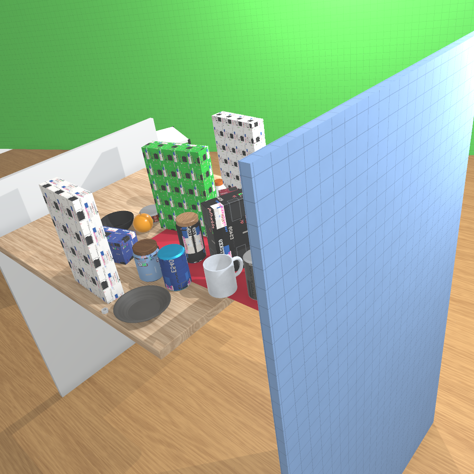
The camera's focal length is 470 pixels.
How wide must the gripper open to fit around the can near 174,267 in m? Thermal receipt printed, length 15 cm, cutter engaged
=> Probably around 0.072 m.
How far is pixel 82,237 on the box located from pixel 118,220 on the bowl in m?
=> Close to 0.482 m.
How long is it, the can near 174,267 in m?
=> It's 0.126 m long.
